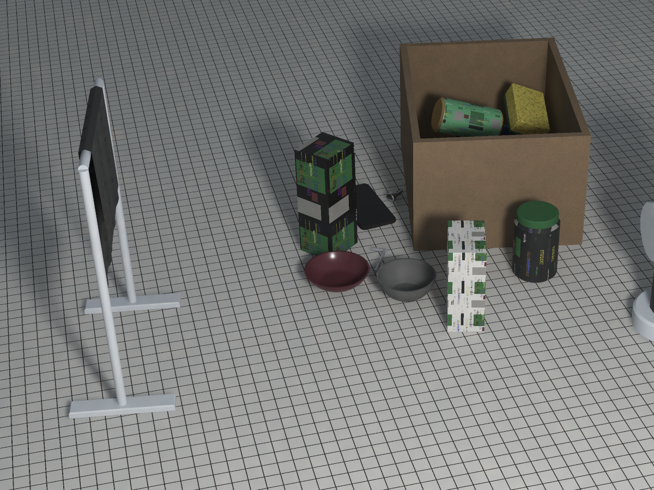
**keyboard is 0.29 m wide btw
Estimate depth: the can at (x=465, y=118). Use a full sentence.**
The depth of the can at (x=465, y=118) is 2.38 m.

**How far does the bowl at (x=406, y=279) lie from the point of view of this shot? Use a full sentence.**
Along the camera's viewing axis, the bowl at (x=406, y=279) is 2.19 m out.

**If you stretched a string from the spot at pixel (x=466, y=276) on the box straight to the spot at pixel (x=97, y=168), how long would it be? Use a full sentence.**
A straight line from the spot at pixel (x=466, y=276) on the box to the spot at pixel (x=97, y=168) would be 0.61 m long.

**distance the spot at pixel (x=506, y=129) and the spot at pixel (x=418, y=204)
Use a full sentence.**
The spot at pixel (x=506, y=129) and the spot at pixel (x=418, y=204) are 0.31 m apart.

